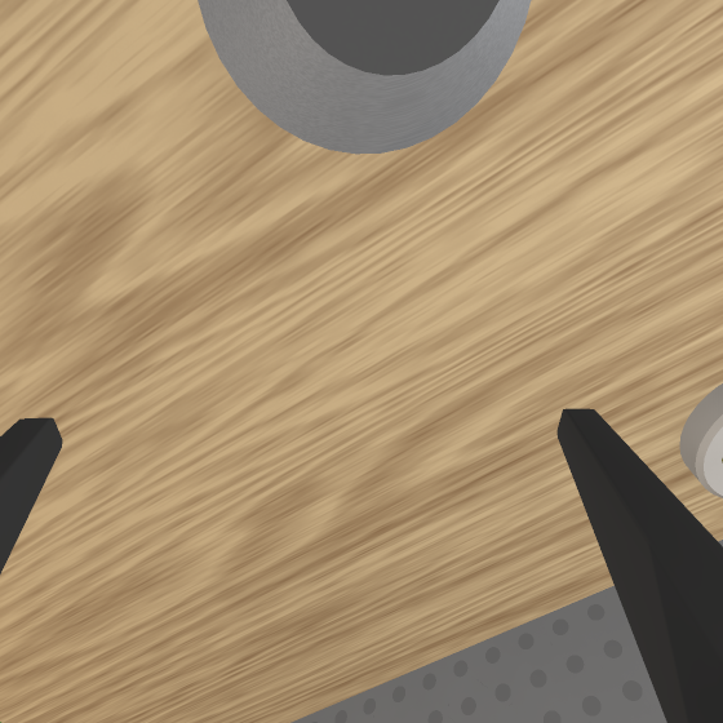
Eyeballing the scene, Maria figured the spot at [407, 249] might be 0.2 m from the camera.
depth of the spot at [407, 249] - 0.27 m.
